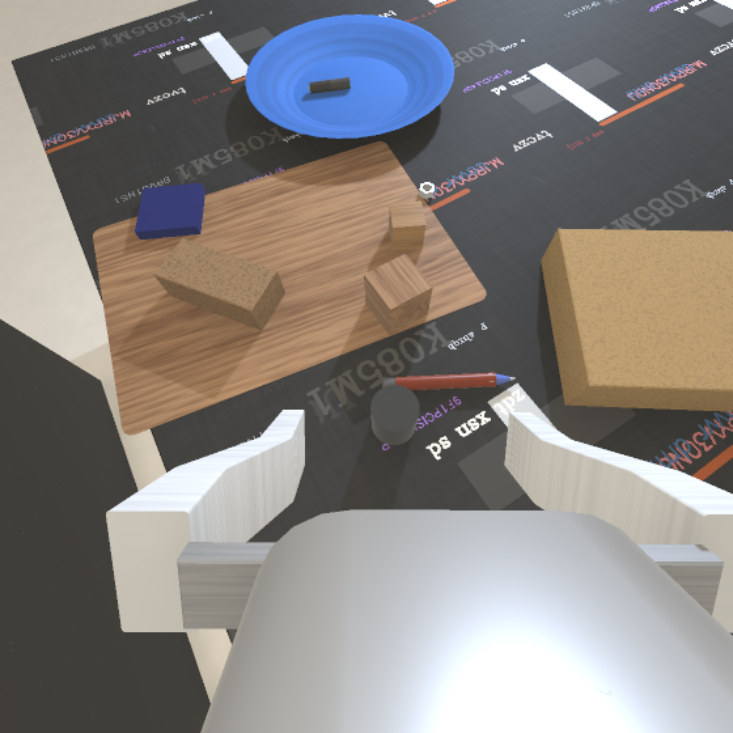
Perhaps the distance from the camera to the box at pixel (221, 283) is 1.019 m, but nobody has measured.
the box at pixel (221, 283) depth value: 0.296 m
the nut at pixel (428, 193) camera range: 0.361 m
